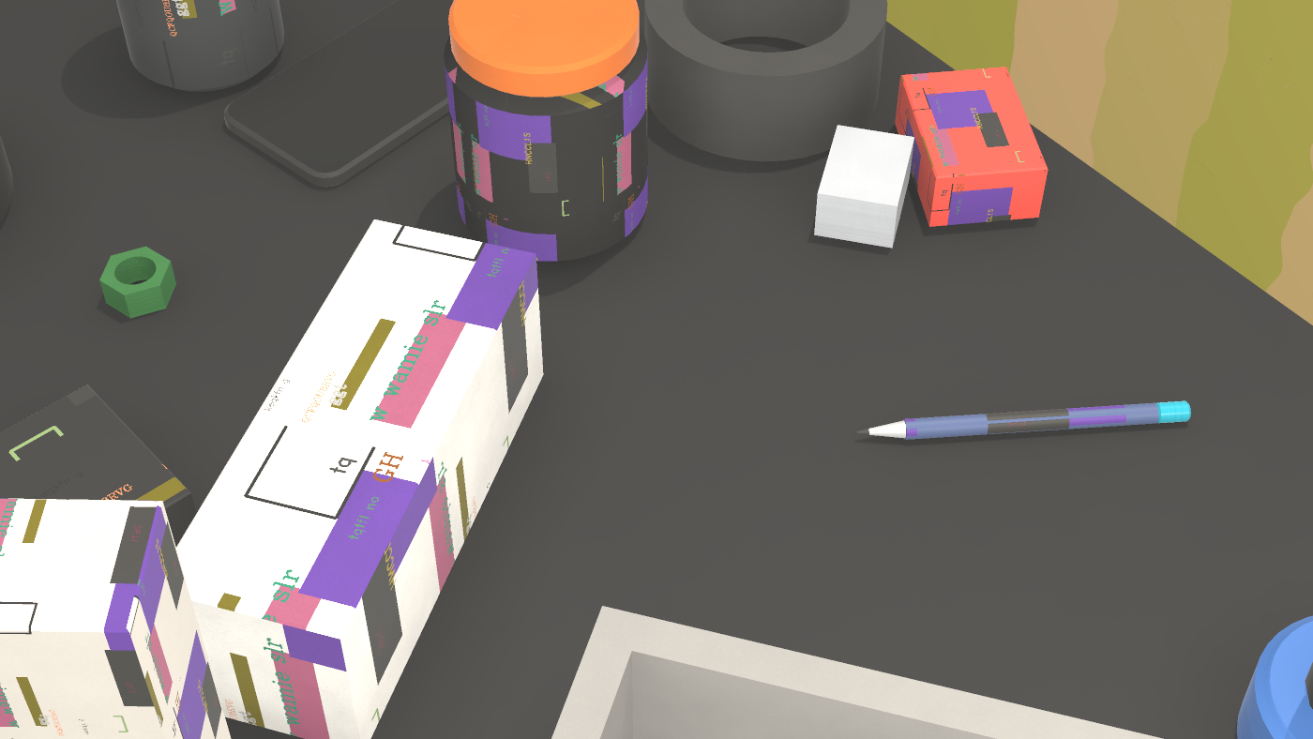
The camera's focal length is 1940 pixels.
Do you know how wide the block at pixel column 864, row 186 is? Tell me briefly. Around 3.6 centimeters, I'd say.
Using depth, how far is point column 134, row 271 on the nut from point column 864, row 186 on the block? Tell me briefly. Roughly 31 centimeters in a straight line.
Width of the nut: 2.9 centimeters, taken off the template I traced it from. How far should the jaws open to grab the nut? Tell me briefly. 2.9 centimeters wide.
